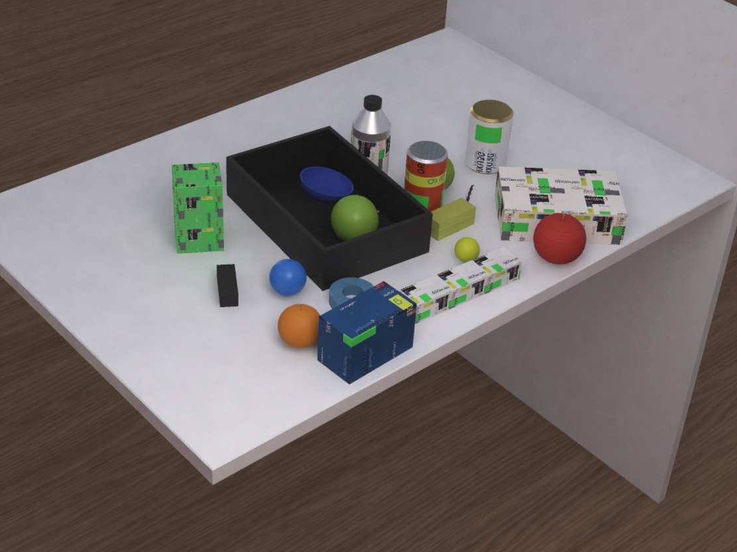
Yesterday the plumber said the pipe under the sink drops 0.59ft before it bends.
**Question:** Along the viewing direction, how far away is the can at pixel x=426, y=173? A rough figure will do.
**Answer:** 7ft.

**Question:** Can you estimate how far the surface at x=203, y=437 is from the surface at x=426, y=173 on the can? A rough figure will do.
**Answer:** 2ft.

